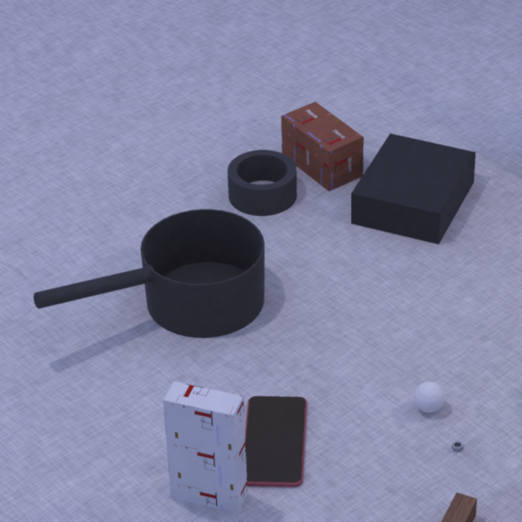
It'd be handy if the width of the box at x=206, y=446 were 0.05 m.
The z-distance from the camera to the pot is 2.59 m.
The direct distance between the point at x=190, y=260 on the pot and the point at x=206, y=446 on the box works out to 0.49 m.
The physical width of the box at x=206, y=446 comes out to 0.1 m.
